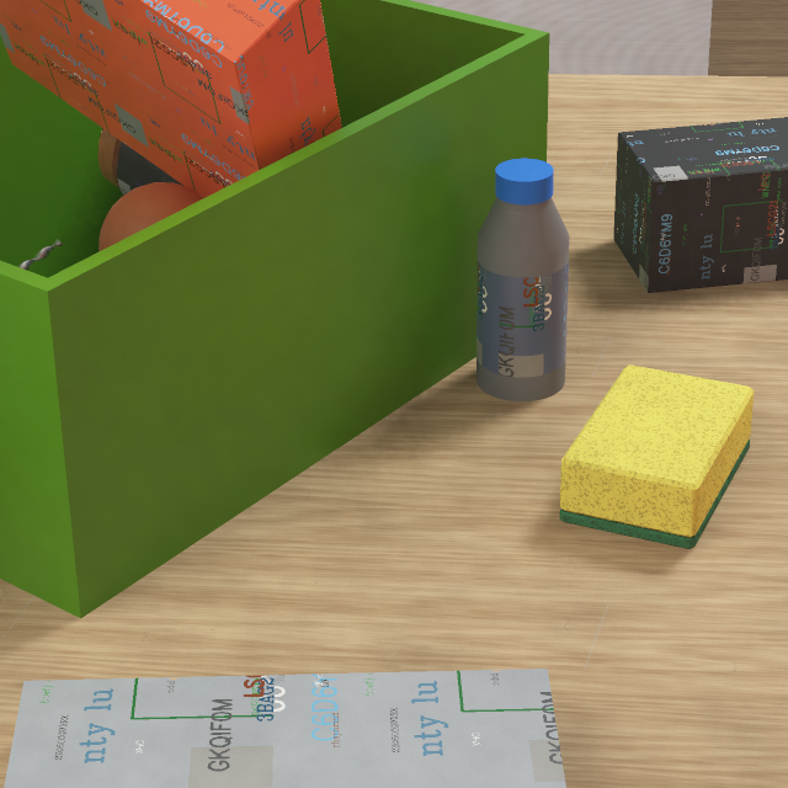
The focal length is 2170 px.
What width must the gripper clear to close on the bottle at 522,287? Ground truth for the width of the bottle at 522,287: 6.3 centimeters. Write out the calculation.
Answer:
Physical span ≈ 6.3 cm (your figure)
No estimate is needed, so the answer is 6.3 cm.
